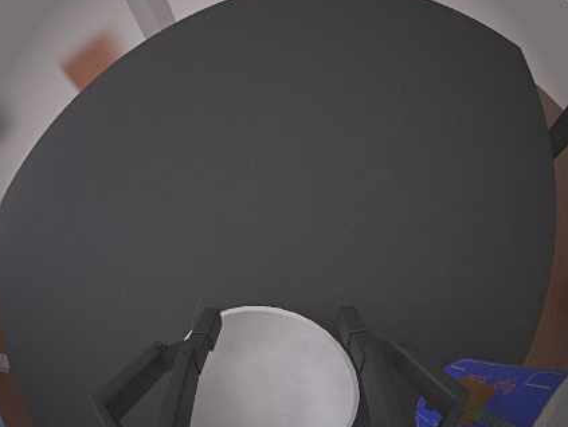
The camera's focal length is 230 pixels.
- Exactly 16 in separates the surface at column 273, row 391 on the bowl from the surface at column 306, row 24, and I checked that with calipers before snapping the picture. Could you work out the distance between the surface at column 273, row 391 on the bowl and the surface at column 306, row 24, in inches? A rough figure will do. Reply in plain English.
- Based on your figure, 16 in.
